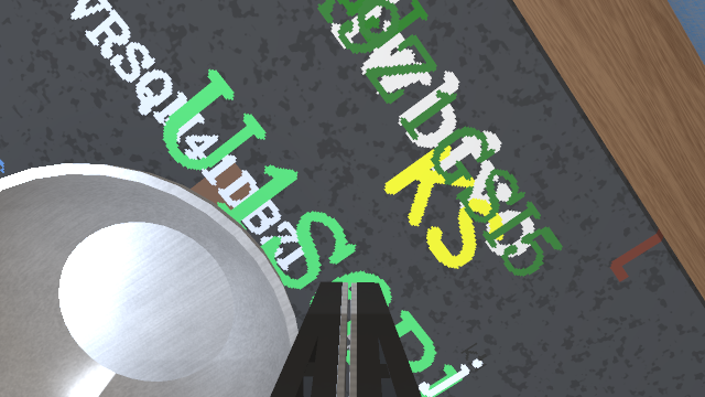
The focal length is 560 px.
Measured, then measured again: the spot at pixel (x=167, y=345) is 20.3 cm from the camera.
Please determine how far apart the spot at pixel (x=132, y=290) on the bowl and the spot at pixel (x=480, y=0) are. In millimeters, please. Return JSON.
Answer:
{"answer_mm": 153}
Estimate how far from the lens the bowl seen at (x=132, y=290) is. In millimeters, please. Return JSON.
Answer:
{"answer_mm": 197}
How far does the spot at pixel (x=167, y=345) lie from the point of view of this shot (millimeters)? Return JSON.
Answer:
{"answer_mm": 203}
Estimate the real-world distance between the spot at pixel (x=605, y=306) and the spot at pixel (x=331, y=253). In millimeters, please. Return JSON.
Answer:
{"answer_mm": 101}
